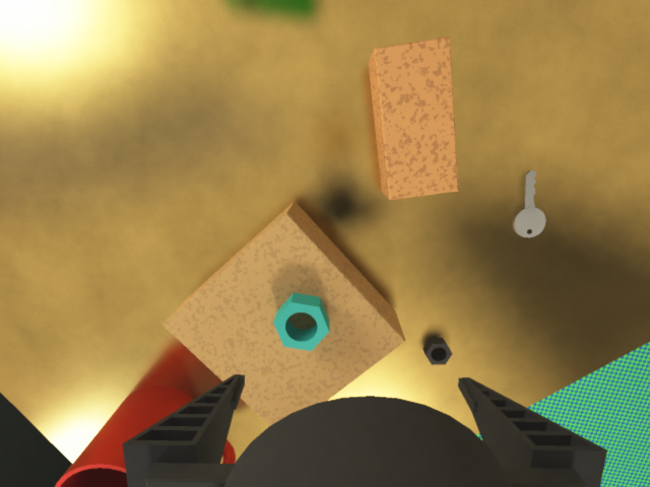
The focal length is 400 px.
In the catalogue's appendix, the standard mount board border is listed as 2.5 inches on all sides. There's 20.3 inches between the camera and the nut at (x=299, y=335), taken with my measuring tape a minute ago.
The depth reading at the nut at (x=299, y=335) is 20.3 inches.
